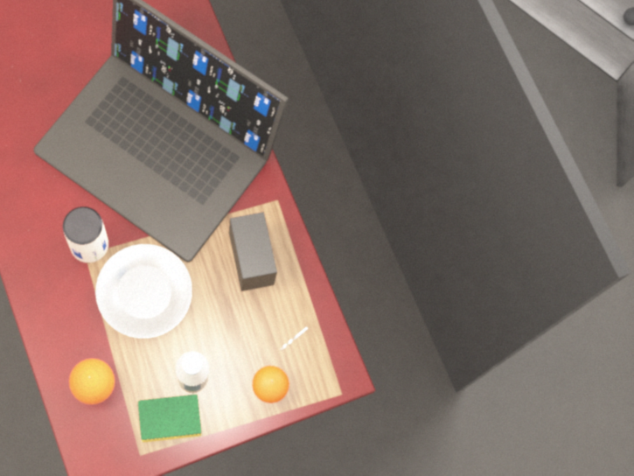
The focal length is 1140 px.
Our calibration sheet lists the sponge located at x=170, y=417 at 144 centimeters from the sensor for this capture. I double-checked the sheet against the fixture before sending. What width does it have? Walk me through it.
Distance from the camera = 144.0 cm (as stated)
Edge pixels: (167, 398), (171, 438)
Size in pixels = sqrt((171 - 167)^2 + (438 - 398)^2) = 40 px
Physical size = distance from the camera * size in pixels / focal length = 144.0 * 40 / 1140 = 5.1 cm
